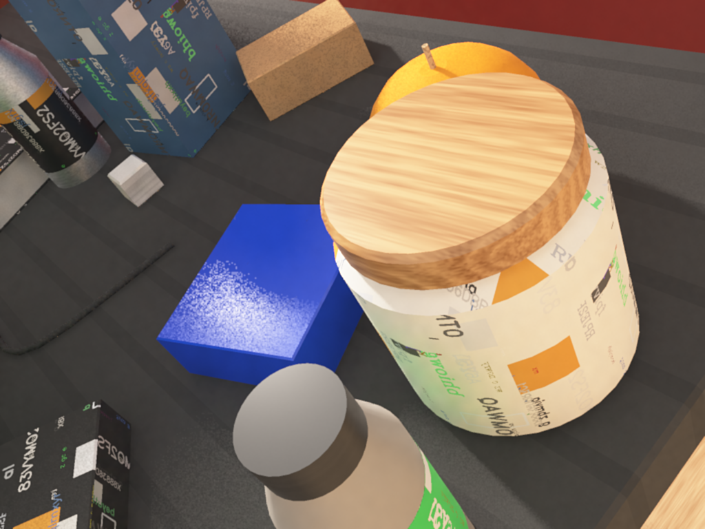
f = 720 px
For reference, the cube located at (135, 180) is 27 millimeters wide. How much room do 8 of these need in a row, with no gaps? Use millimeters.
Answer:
216
